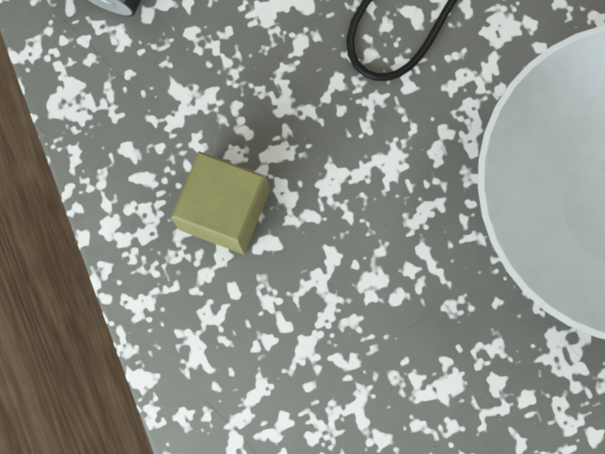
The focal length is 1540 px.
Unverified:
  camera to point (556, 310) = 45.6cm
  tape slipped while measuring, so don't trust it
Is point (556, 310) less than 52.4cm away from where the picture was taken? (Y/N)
N.
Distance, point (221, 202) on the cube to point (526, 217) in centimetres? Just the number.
15.3
